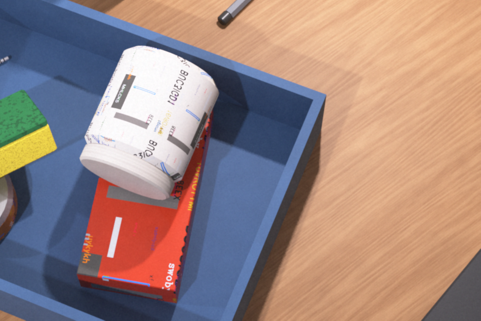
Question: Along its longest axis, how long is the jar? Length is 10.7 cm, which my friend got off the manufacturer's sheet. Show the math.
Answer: Actual size = 10.7 cm, as given
So the length is 10.7 cm.
